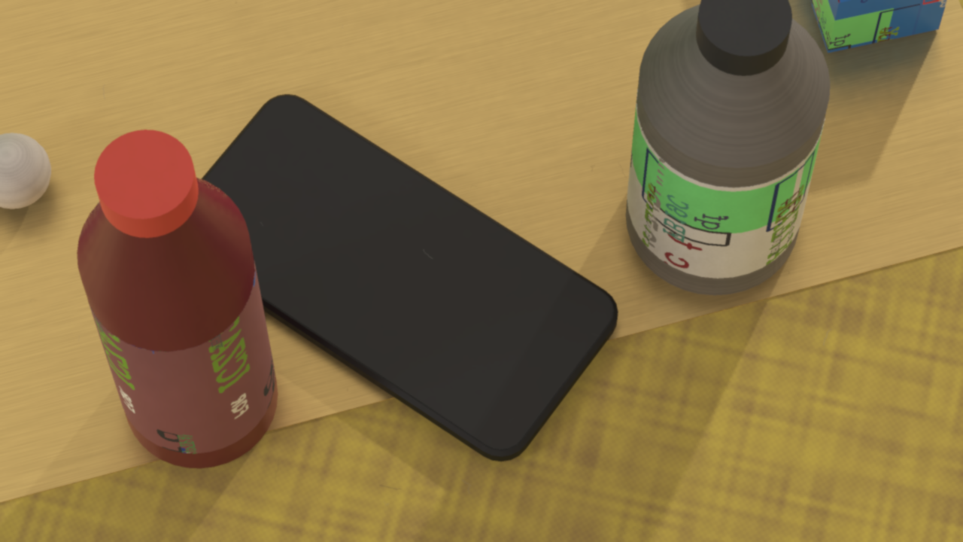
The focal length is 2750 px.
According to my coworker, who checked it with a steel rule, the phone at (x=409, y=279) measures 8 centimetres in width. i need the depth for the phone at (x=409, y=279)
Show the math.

Physical span ≈ 8.0 cm (your figure)
Edge pixels: (338, 360), (449, 191)
Span in pixels = √((449 - 338)² + (360 - 191)²) = 202 px
Depth = focal length · physical span / span in pixels = 2750 · 8.0 / 202 = 108.9 cm
